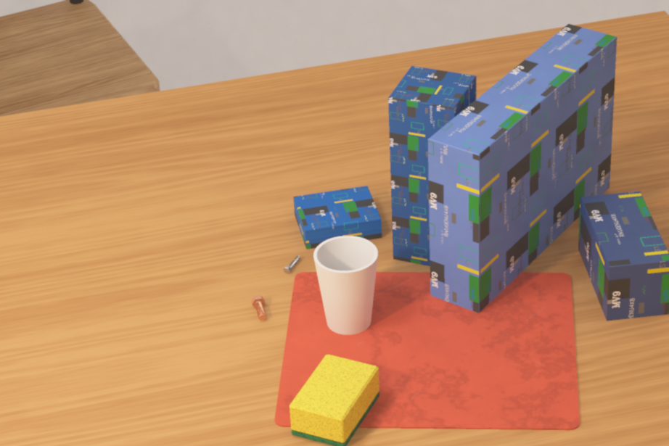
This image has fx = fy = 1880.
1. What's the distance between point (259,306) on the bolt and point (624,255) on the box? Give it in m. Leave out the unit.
0.38
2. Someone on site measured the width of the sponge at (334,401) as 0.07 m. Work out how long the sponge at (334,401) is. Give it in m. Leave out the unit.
0.1
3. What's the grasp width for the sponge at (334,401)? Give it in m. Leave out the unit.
0.07
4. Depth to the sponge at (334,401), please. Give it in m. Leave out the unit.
1.89
